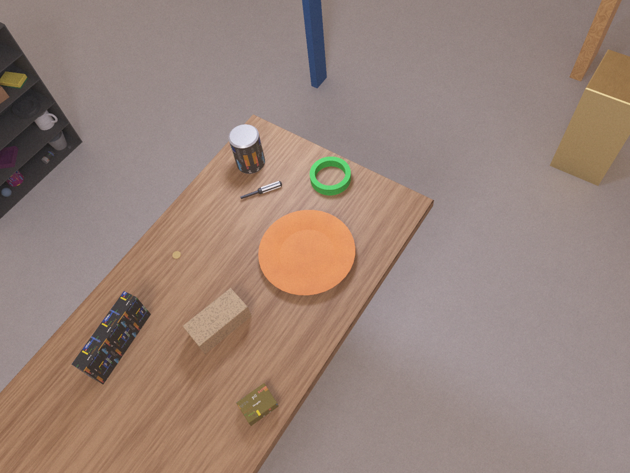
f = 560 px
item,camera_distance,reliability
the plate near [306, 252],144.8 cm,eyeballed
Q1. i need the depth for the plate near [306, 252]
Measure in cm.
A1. Approximately 129.8 cm

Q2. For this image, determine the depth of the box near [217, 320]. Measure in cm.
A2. Approximately 117.7 cm

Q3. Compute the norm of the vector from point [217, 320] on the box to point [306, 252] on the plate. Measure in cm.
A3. Approximately 26.1 cm

